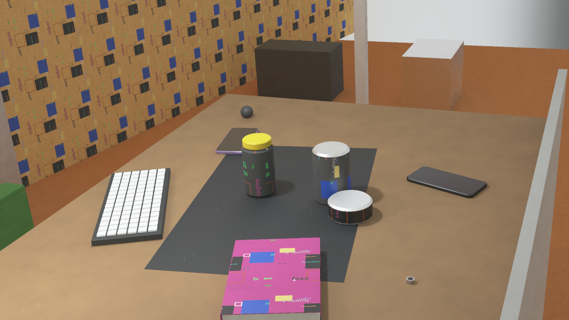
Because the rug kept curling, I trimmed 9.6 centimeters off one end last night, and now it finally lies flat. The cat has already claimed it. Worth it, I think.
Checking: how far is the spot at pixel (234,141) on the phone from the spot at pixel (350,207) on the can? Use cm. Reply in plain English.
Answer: The spot at pixel (234,141) on the phone and the spot at pixel (350,207) on the can are 49.4 centimetres apart.
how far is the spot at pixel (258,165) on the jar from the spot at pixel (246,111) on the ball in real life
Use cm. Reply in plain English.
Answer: In the real scene, the spot at pixel (246,111) on the ball and the spot at pixel (258,165) on the jar are separated by 47.5 centimetres, point to point.
